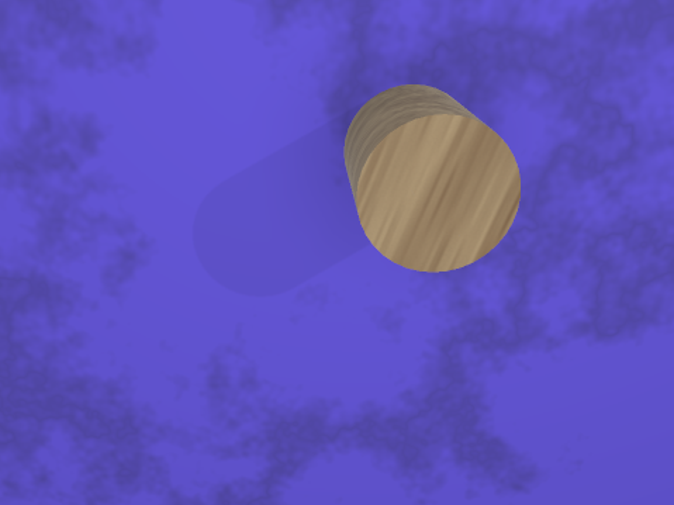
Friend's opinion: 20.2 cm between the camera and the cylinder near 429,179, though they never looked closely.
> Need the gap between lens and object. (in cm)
22.5 cm
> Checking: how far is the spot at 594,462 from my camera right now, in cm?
34.5 cm
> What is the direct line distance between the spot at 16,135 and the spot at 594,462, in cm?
29.5 cm
